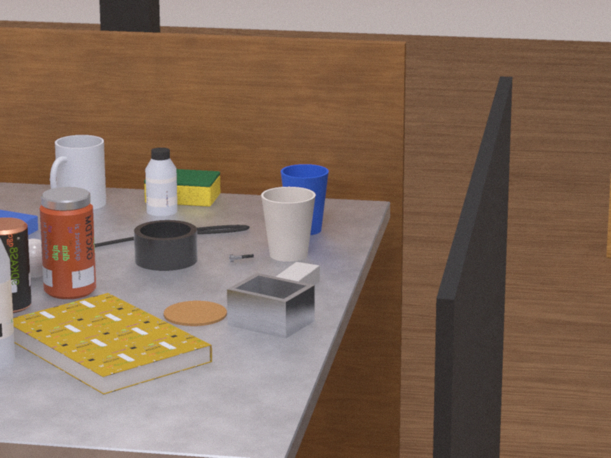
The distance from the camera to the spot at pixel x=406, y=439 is 3.8 metres.
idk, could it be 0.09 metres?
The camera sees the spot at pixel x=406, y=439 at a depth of 3.8 metres.
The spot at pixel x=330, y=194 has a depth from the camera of 3.22 metres.
